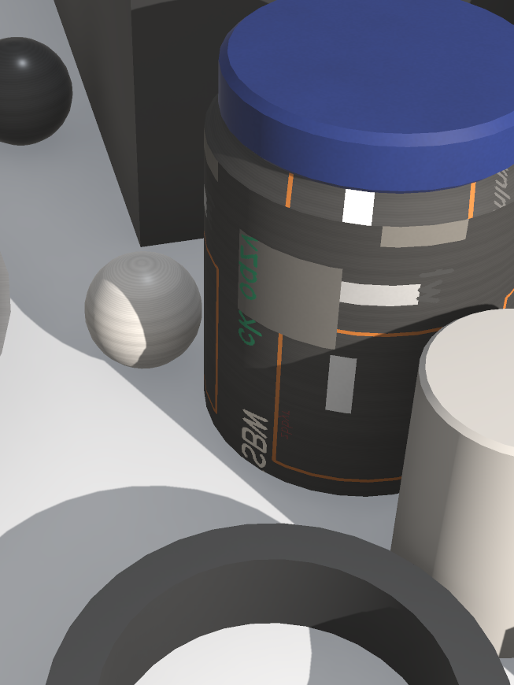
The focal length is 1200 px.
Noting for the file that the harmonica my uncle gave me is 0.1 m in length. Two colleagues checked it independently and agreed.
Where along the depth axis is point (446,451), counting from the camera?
Point (446,451) sits about 0.253 m away.
